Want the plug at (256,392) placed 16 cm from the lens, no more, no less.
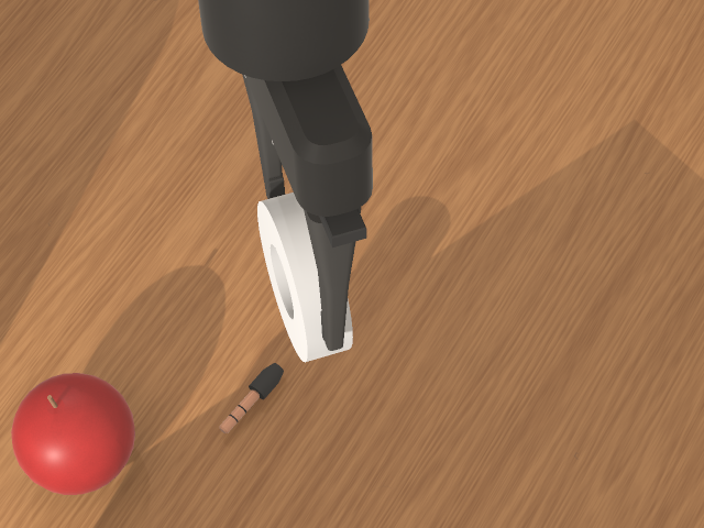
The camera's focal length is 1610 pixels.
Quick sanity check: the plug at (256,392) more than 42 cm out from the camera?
Yes
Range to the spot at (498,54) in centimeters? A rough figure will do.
105 cm
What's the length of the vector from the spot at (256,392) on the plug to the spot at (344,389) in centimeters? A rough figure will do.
5 cm
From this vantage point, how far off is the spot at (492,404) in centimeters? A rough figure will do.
90 cm
